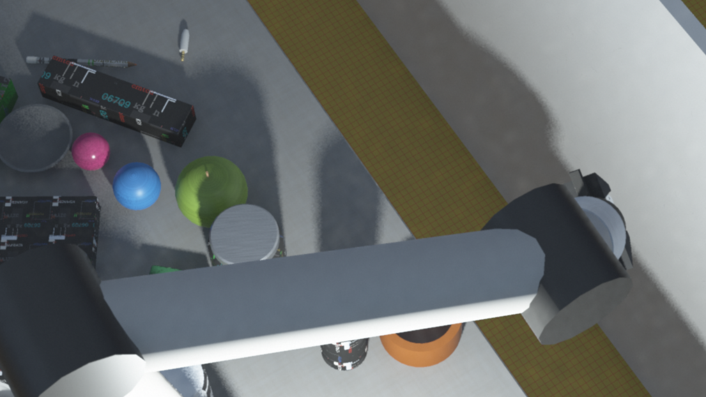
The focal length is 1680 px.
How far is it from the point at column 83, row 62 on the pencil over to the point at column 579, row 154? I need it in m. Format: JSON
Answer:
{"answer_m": 0.683}
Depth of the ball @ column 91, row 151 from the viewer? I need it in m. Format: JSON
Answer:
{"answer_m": 1.987}
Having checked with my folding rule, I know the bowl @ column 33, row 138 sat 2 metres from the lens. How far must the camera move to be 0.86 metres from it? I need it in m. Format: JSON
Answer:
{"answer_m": 1.14}
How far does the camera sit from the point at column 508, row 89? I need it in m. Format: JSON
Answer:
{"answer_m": 2.361}
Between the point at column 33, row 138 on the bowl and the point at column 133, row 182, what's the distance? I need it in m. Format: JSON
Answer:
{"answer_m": 0.167}
